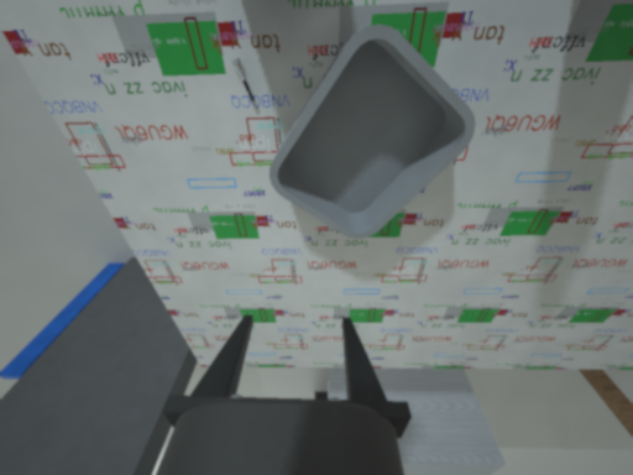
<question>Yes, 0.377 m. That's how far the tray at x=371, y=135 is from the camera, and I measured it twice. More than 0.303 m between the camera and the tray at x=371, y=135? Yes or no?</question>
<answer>yes</answer>
